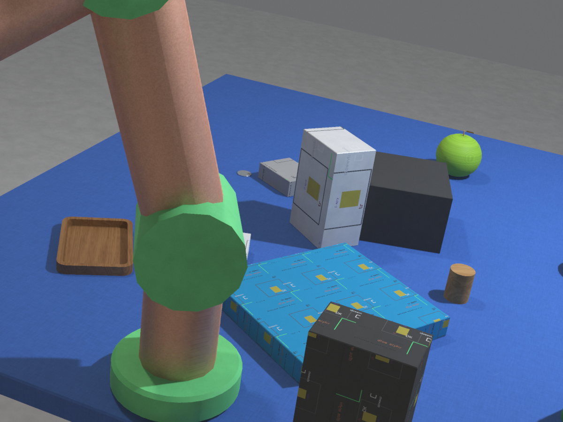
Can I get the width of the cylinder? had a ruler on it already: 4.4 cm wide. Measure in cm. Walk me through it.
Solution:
True size = 4.4 cm (from the question)
No estimate is needed, so the answer is 4.4 cm.
